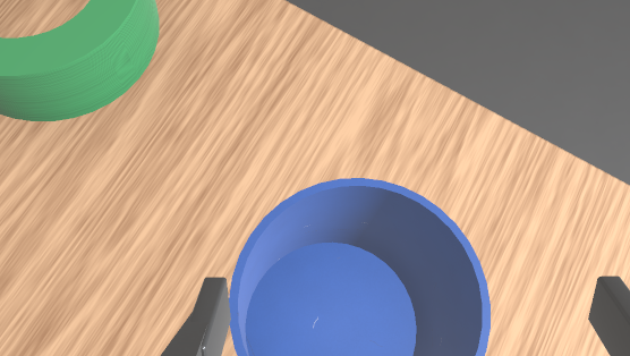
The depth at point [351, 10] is 1.17 metres.
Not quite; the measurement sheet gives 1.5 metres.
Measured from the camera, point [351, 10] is 1.5 metres away.
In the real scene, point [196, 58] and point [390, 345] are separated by 0.24 metres, point to point.
